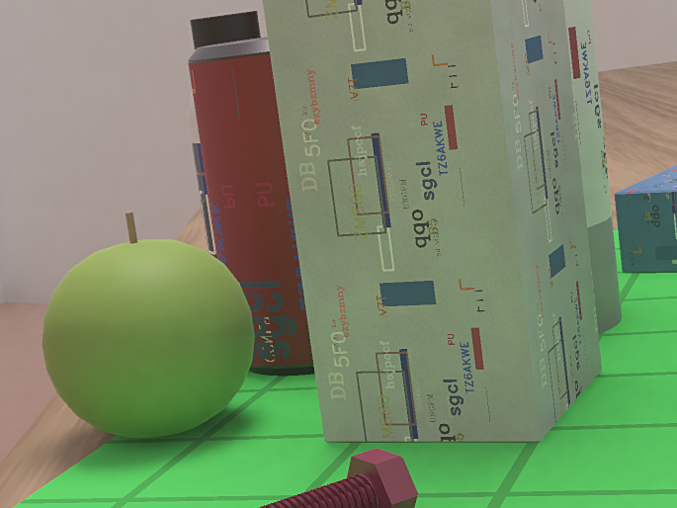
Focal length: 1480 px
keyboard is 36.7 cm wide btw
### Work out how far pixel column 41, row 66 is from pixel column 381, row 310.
398.6 cm

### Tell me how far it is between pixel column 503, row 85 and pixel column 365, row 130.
4.3 cm

